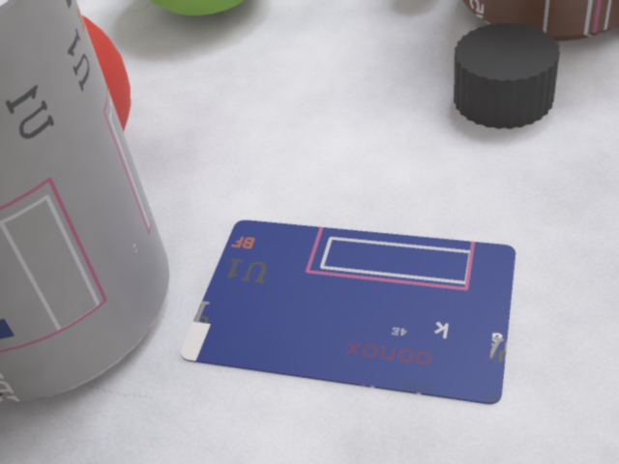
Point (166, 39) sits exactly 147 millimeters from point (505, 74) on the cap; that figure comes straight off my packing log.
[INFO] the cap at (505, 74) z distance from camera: 260 millimeters
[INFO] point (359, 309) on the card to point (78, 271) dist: 77 millimeters
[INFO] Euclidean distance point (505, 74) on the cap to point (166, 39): 147 millimeters
